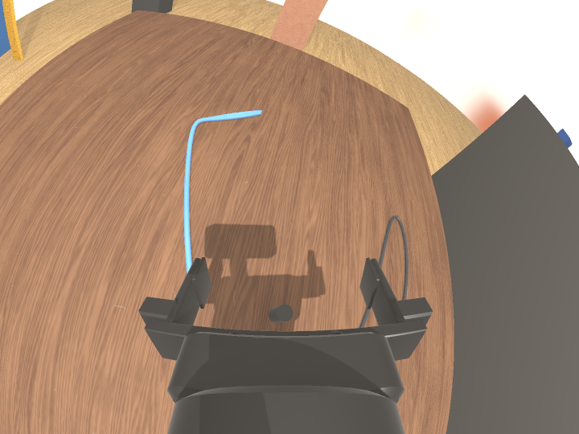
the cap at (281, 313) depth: 190 mm
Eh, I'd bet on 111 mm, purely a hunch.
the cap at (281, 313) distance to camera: 190 mm
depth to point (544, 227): 339 mm
